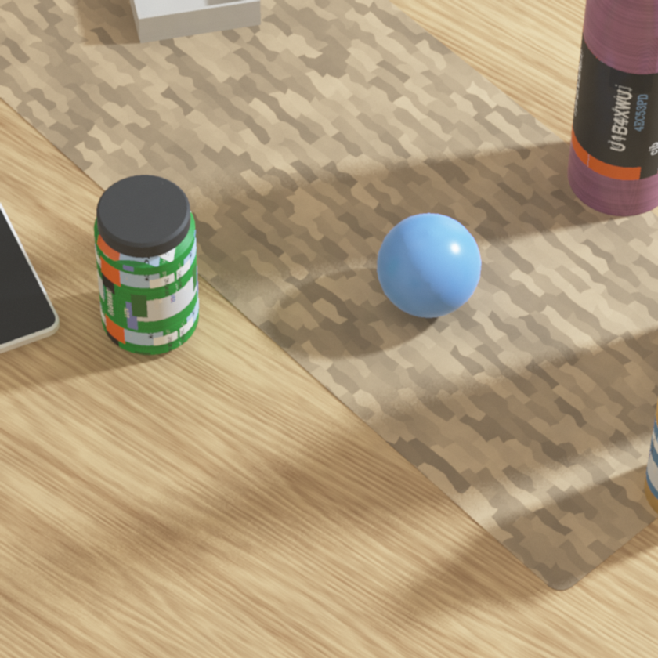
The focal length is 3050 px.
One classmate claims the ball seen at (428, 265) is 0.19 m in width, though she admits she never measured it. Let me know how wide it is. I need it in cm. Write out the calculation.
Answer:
Depth ≈ 206.6 cm
Opposite edges: (377, 265), (480, 265)
Apparent size = 480 − 377 = 103 px
Real size = depth × apparent size / focal length = 206.6 × 103 / 3050 = 7.0 cm
